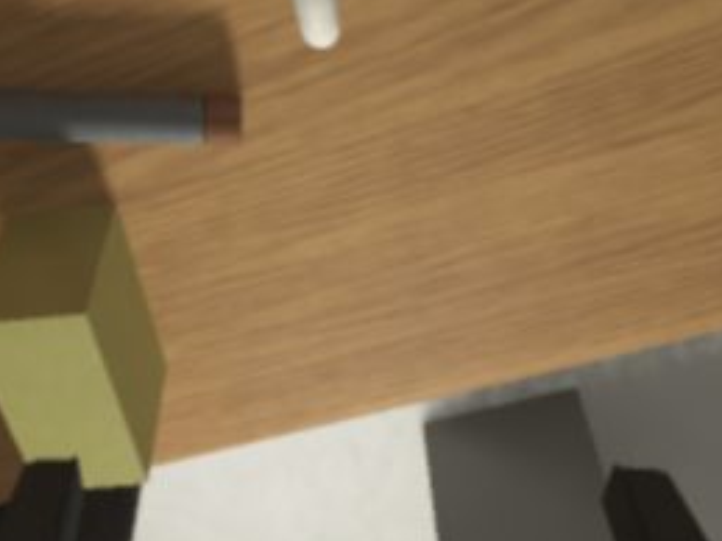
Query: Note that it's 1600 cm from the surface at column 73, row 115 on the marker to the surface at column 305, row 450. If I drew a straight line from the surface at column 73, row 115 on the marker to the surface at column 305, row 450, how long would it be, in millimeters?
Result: About 1577 mm, going by the photo. Is 1600 cm a typo?
